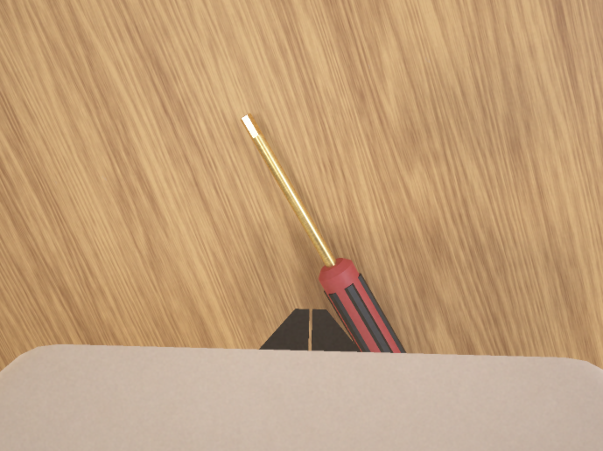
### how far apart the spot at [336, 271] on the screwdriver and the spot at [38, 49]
16.9cm

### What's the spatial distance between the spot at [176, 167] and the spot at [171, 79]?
4cm

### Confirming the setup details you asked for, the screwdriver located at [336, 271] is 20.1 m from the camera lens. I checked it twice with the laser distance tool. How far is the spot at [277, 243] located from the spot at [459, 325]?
9.8cm

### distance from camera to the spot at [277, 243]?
21.8cm

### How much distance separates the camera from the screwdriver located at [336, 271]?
It looks closer to 20.1cm, so I'd double-check that 20.1 m.

